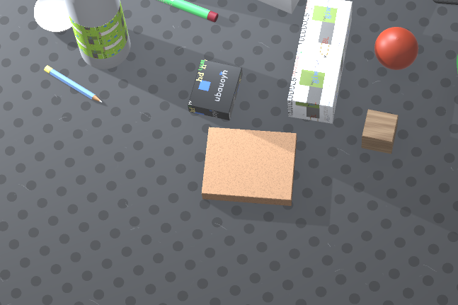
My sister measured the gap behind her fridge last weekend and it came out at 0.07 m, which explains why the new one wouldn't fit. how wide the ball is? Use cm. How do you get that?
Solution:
Distance ~ 254.9 cm
Opposite edges: (374, 48), (418, 48)
Apparent size = 418 - 374 = 44 px
Focal length ~ 1560 px
Physical size = distance * apparent size / focal length = 254.9 * 44 / 1560 = 7.2 cm
